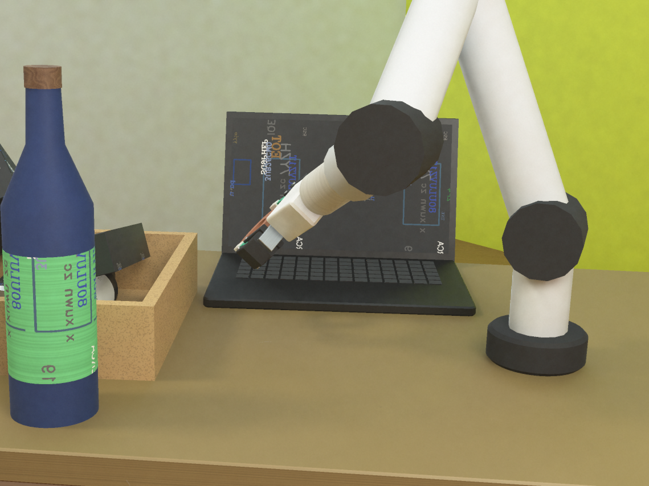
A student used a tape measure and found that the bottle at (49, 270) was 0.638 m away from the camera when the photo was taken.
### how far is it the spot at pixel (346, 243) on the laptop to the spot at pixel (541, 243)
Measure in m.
As the crow flies, the spot at pixel (346, 243) on the laptop to the spot at pixel (541, 243) is 0.359 m.

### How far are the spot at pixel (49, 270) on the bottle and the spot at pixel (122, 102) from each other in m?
The direct distance between the spot at pixel (49, 270) on the bottle and the spot at pixel (122, 102) works out to 2.518 m.

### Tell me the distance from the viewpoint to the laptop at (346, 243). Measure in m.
Seen from the camera, the laptop at (346, 243) lies at a depth of 1.096 m.

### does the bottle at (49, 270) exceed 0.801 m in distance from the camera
Nope.

